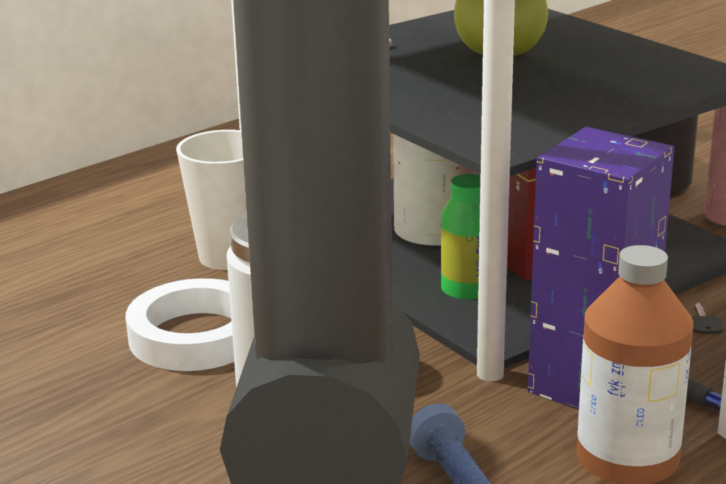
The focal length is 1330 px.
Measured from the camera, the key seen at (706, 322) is 42.2in away.
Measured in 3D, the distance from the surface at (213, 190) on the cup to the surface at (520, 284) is 10.7in.
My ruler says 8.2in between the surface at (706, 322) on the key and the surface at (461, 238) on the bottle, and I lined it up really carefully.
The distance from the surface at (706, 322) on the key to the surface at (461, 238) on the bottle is 8.2in.
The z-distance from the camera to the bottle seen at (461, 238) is 42.9in.
